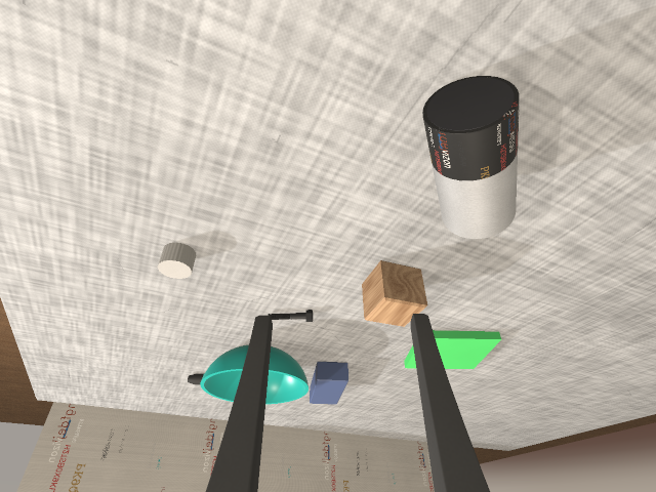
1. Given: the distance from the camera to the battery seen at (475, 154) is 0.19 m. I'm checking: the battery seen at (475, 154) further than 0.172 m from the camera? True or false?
True
